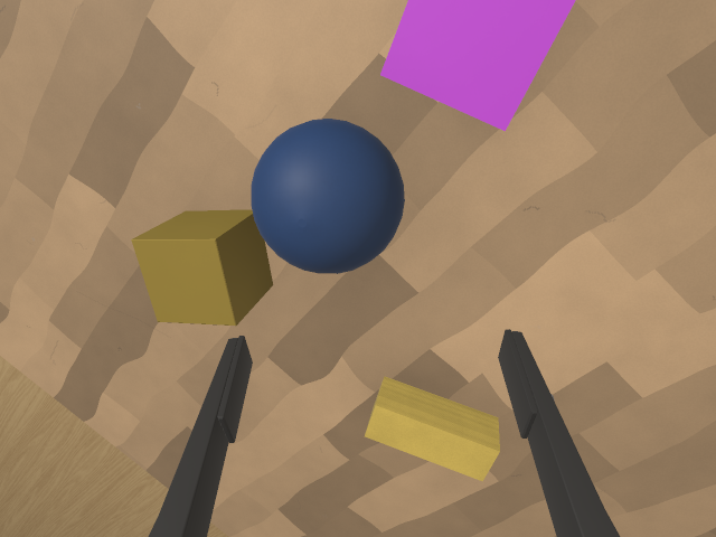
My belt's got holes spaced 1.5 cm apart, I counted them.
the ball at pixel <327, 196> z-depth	16 cm
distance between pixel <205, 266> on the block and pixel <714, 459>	29 cm
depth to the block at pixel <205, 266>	21 cm
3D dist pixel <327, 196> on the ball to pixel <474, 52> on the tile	9 cm
